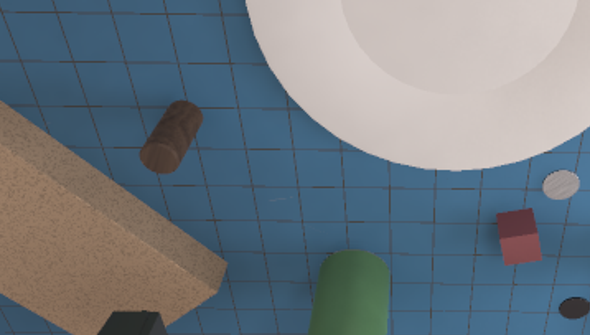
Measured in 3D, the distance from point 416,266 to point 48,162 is 25.6 centimetres.
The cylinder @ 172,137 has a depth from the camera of 37.3 centimetres.
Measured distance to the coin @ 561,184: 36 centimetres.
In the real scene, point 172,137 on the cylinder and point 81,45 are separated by 7.4 centimetres, point to point.
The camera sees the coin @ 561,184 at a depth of 36 centimetres.
